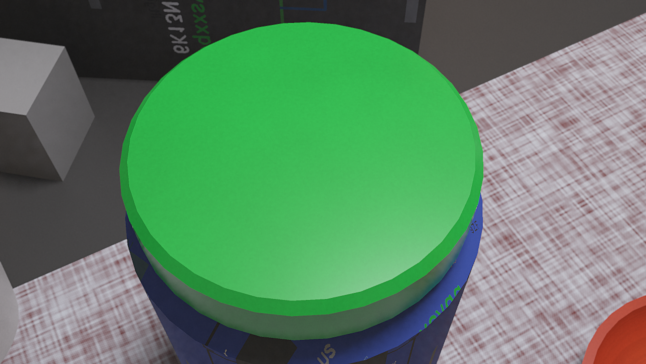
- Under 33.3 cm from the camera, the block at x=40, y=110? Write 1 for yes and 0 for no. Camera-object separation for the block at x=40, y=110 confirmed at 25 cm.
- 1
